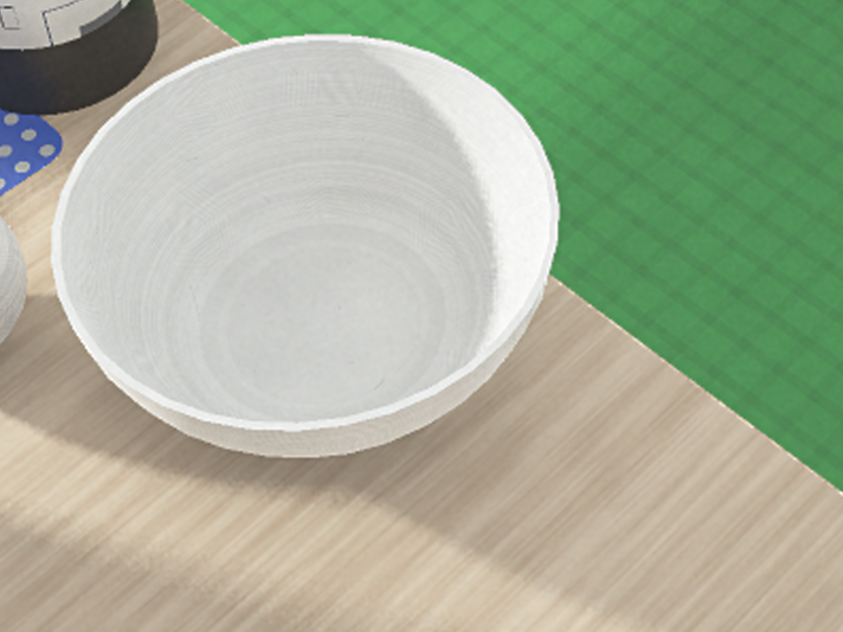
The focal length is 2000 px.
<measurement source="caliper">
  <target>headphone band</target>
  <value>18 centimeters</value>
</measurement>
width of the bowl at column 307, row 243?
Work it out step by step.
Depth ≈ 71.3 cm
Edges: (52, 245), (554, 245)
Size in pixels = 554 - 52 = 502 px
Actual size = depth × size in pixels / focal length = 71.3 × 502 / 2000 = 17.9 cm
